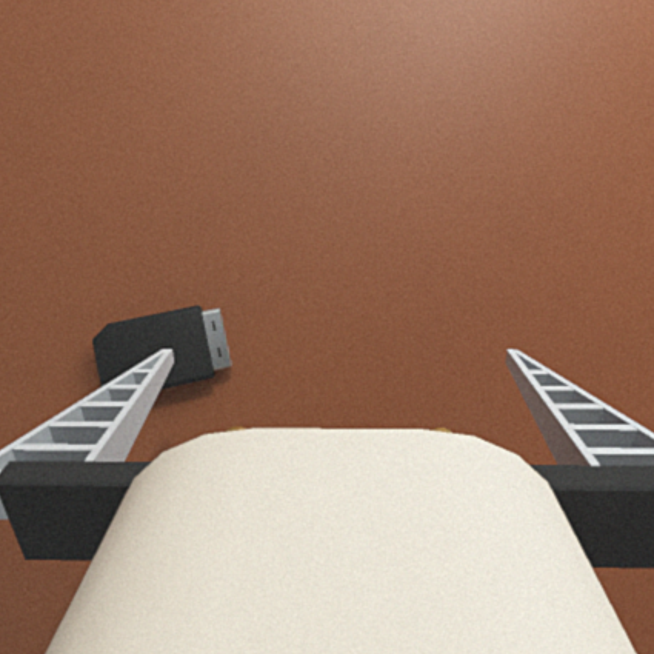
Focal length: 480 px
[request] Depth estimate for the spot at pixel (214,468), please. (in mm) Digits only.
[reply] 69
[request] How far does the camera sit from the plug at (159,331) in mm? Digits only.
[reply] 168
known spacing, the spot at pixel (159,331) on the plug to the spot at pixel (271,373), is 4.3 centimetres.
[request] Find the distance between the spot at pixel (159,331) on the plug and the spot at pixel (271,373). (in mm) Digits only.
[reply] 43
